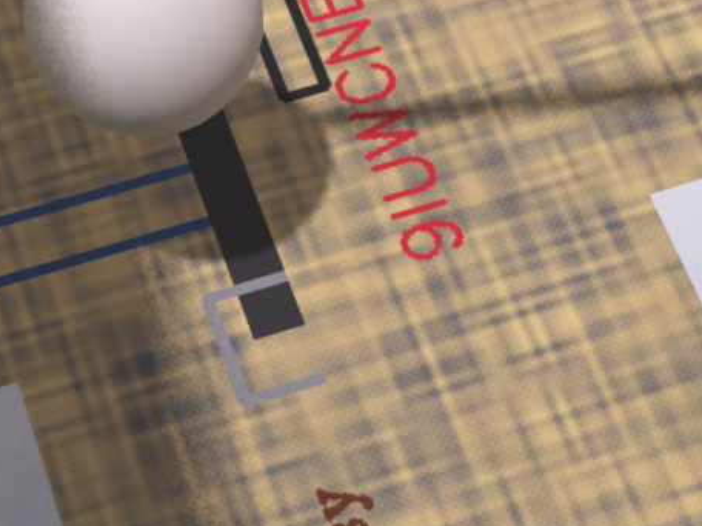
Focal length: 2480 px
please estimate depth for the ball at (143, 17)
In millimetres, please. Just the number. 392
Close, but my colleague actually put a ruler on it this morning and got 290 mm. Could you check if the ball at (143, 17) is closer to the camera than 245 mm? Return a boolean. false
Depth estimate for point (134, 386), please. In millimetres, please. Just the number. 325
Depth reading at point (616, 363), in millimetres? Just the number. 326
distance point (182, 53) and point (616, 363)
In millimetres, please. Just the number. 75
